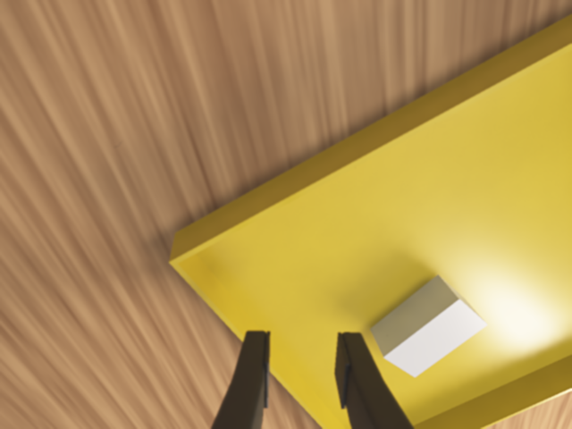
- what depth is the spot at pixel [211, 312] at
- Looks like 7.9 inches.
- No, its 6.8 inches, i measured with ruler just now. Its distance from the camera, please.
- The stated value is 6.8 inches.
